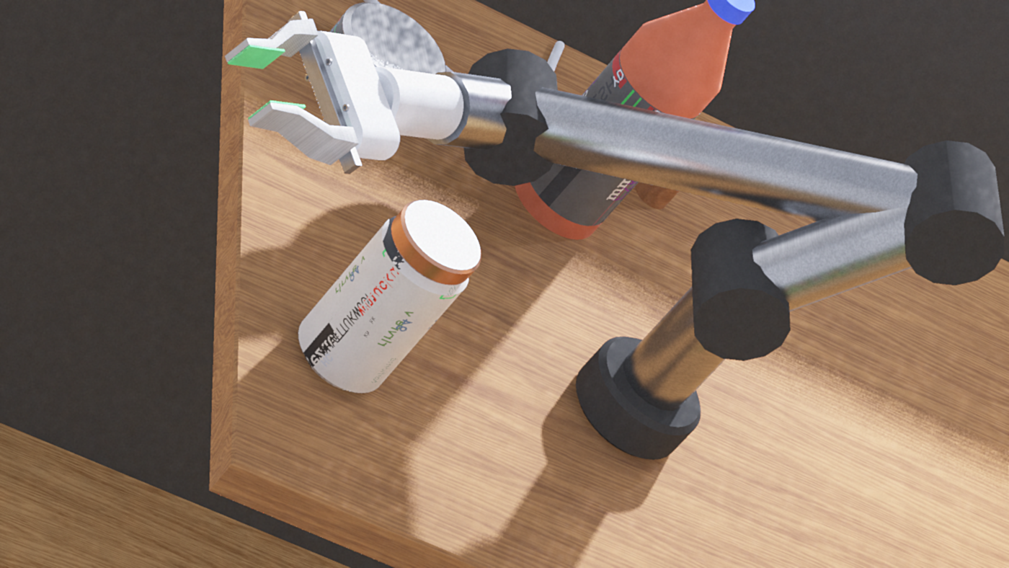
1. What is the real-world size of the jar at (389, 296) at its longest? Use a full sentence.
The overall length of the jar at (389, 296) works out to 0.13 meters.
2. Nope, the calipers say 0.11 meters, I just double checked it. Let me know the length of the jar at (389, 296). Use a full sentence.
The true length of the jar at (389, 296), not its pixel size, is 0.11 meters.
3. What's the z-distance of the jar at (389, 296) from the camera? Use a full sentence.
The jar at (389, 296) is at a depth of 1.92 meters.
